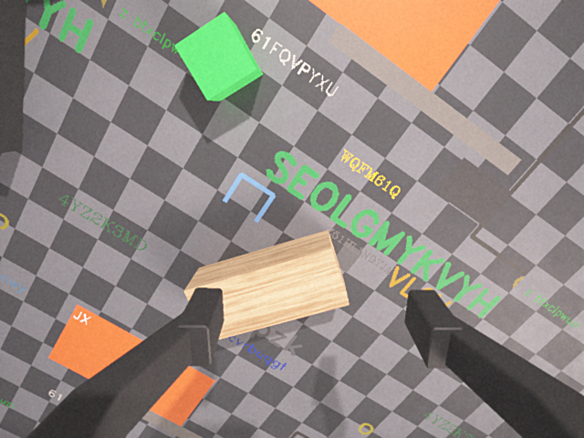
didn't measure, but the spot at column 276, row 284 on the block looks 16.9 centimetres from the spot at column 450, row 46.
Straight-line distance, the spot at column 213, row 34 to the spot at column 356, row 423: 32.5 centimetres.
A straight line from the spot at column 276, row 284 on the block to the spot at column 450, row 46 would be 18.8 centimetres long.
